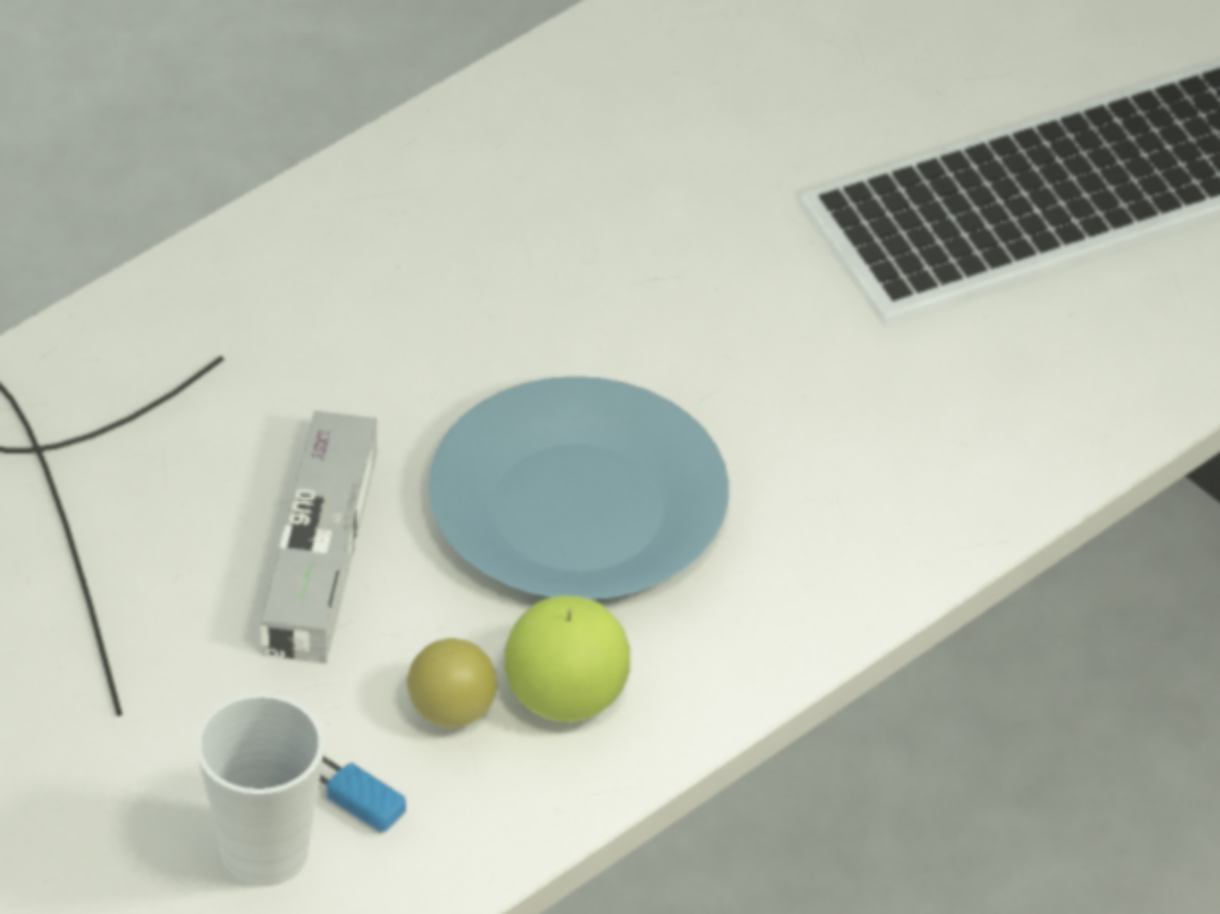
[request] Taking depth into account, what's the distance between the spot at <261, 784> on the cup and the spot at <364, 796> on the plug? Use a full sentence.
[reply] The direct distance between the spot at <261, 784> on the cup and the spot at <364, 796> on the plug works out to 0.06 m.
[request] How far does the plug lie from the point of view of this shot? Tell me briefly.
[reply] Measured from the camera, the plug is 2.77 m away.
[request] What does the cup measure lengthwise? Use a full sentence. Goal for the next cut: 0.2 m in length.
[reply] The span of the cup along its longest direction is 0.12 m.
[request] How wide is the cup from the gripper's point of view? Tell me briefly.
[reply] The width of the cup is 0.07 m.
